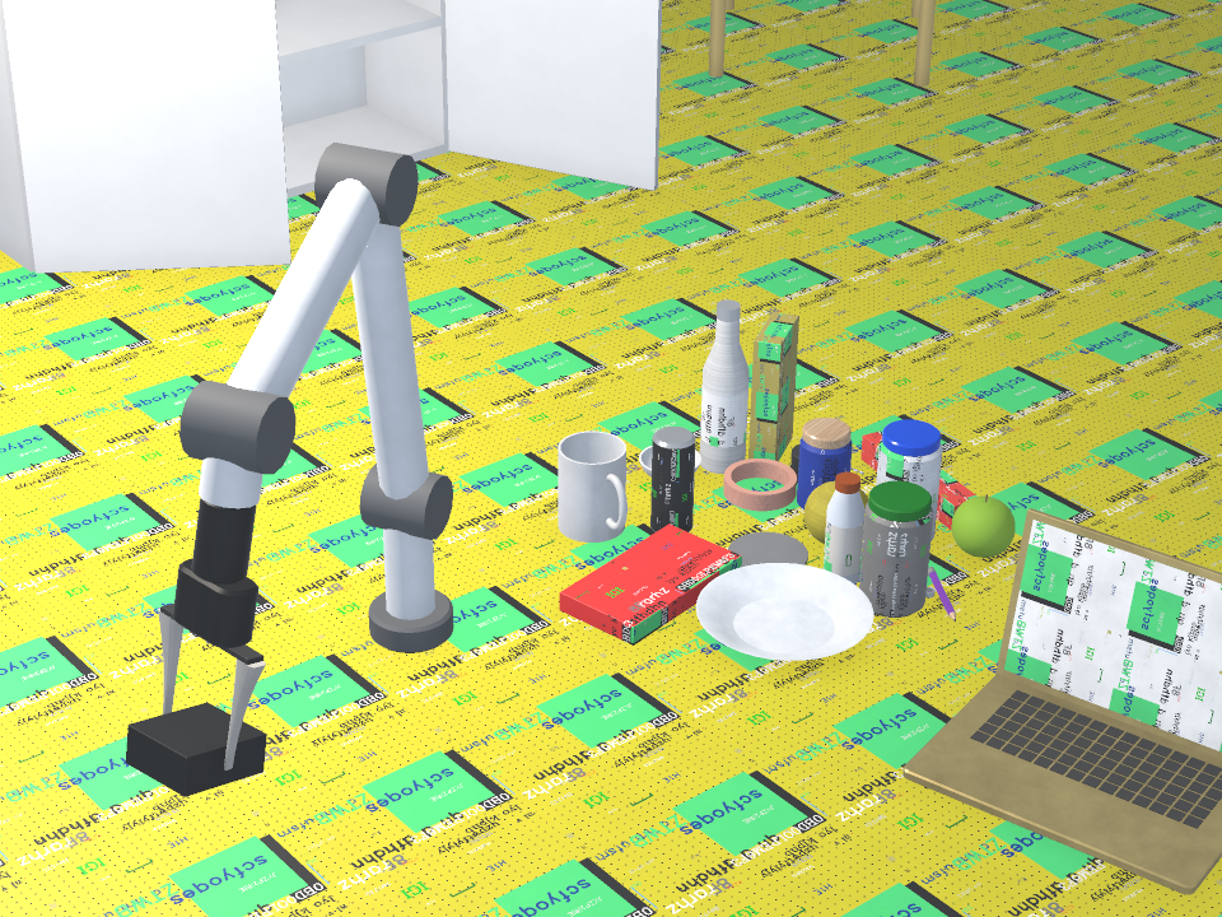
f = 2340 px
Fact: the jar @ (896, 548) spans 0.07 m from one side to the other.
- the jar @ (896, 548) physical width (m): 0.07
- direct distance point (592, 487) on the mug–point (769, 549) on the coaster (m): 0.21
